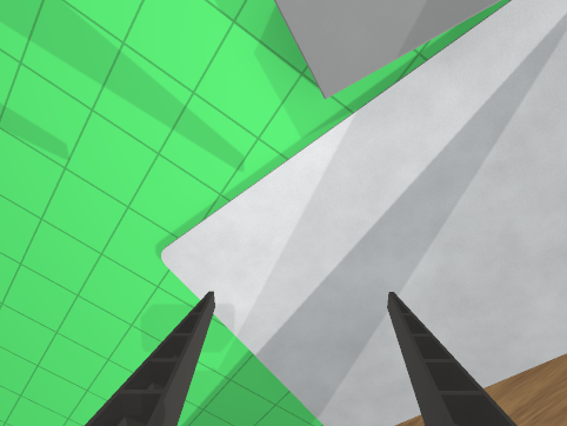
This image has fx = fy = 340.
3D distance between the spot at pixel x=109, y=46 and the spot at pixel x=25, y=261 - 17.4 centimeters
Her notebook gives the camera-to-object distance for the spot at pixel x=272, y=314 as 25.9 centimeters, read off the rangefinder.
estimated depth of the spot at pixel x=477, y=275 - 22.9 centimeters
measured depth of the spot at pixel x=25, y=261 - 26.5 centimeters
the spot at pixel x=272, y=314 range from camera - 25.9 centimeters
